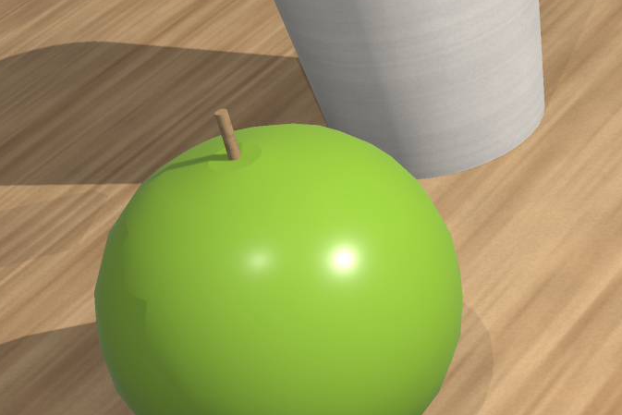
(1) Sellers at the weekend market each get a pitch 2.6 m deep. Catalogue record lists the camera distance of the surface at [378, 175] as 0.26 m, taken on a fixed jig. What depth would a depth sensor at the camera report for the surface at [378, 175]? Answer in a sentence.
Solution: The depth is 0.26 m.
